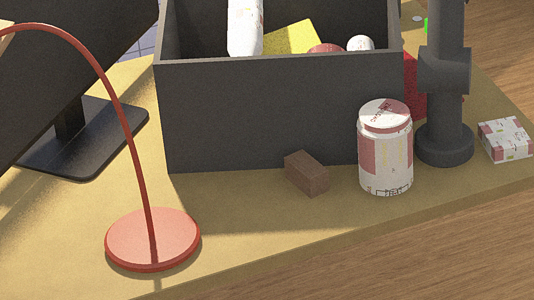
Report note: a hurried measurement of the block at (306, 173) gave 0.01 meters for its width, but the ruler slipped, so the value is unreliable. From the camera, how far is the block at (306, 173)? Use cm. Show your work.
Actual span: about 5.4 cm
Opposite edges: (296, 186), (317, 161)
Apparent span = sqrt((317 - 296)^2 + (186 - 161)^2) = 33 px
Focal length: about 1460 px
Depth = focal length * actual span / apparent span = 1460 * 5.4 / 33 = 238.9 cm
